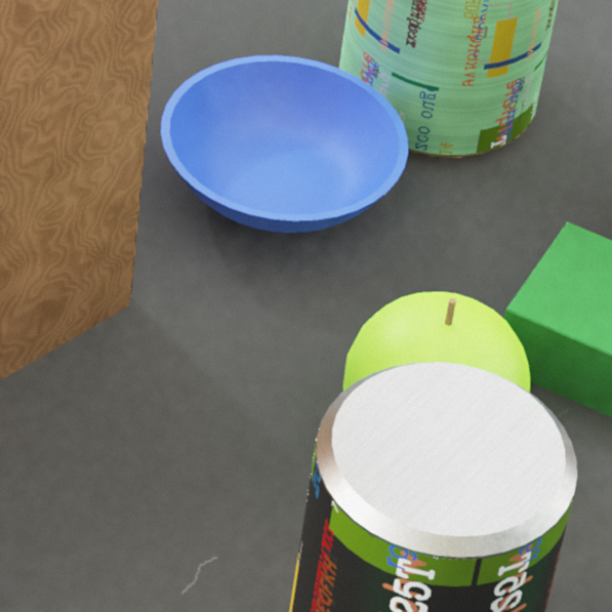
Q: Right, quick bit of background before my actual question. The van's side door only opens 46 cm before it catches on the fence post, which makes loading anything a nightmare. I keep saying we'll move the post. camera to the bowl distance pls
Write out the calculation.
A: True size ≈ 8.6 cm
Edge pixels: (163, 144), (407, 144)
Size in pixels = 407 − 163 = 244 px
Focal length ≈ 3110 px
Depth = focal length × true size / size in pixels = 3110 × 8.6 / 244 = 109.6 cm
